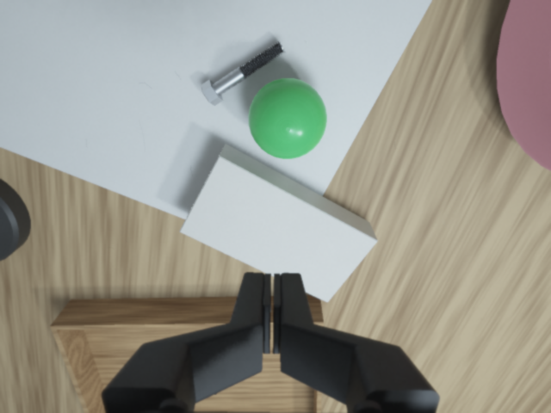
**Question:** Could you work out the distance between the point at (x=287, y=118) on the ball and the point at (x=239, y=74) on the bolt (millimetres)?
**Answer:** 60 mm

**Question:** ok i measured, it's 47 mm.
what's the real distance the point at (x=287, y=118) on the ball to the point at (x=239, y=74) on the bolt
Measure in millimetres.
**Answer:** 47 mm

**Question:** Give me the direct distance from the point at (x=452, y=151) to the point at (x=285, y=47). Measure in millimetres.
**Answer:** 125 mm

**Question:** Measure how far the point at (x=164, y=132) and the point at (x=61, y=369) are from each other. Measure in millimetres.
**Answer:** 250 mm

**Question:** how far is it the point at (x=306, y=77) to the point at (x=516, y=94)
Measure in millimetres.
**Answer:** 119 mm

